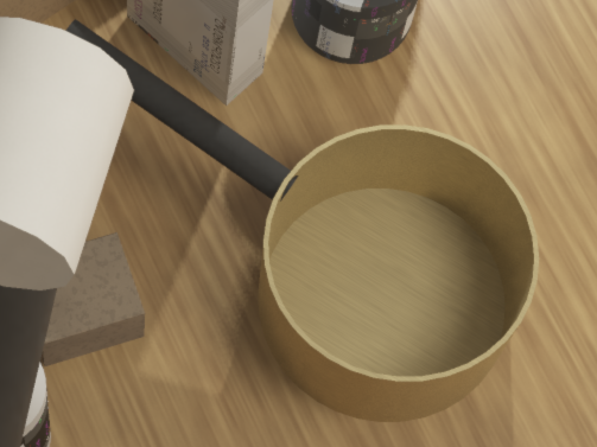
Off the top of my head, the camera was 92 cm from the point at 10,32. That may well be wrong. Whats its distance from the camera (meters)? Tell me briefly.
Close to 0.646 m.
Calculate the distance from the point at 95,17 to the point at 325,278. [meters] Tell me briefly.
Somewhere around 0.247 m.
